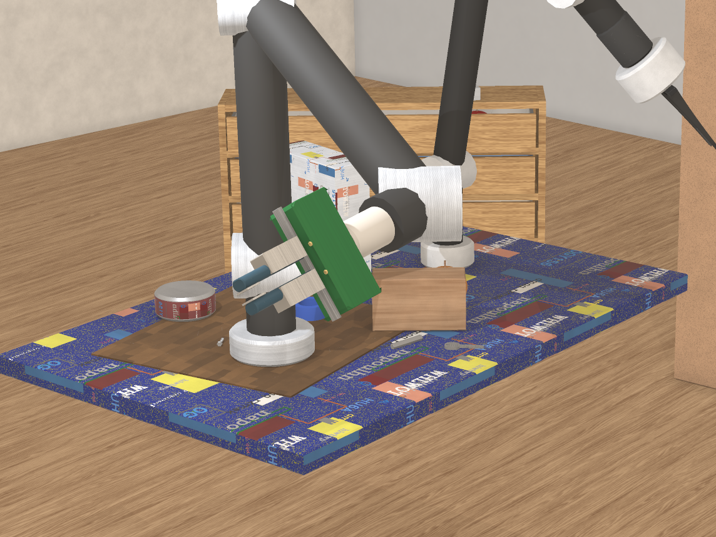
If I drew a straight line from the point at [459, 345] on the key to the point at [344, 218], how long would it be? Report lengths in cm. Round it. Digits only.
28
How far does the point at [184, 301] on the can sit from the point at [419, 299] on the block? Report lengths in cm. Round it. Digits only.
33
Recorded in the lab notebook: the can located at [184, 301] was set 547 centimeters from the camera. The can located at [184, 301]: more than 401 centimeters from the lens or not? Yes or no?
Yes
